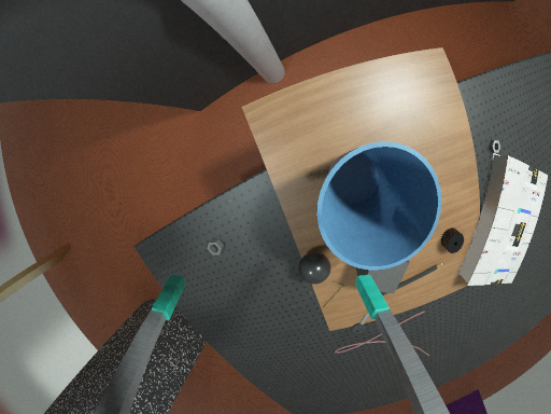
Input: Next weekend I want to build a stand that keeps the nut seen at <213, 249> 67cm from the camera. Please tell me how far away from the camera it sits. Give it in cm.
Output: Somewhere near 29.1cm.
